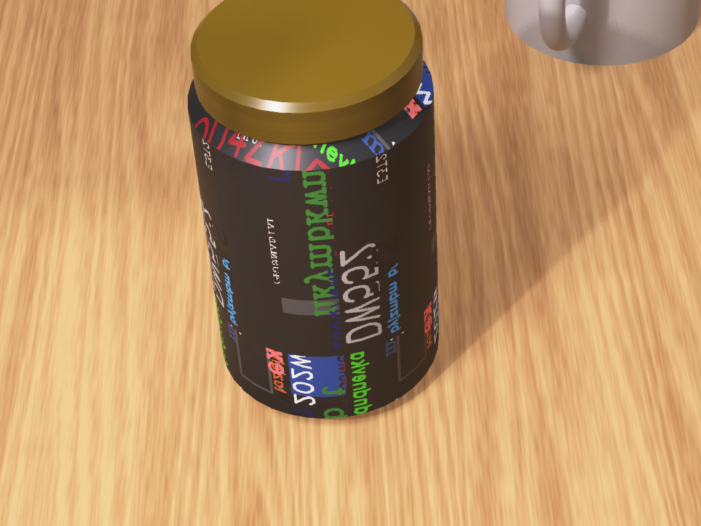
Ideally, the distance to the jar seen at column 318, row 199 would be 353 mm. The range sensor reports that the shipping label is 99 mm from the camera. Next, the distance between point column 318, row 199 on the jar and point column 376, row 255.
31 mm.
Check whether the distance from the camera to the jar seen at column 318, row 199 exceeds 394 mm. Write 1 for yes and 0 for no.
1
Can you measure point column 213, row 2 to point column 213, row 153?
256 mm.
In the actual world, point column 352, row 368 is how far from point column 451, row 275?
81 mm.
